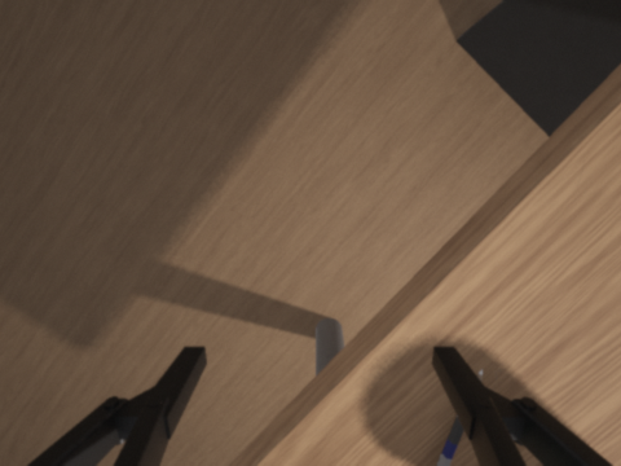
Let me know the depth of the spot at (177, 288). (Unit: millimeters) about 1079 mm
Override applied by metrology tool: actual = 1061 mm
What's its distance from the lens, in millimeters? 1061 mm
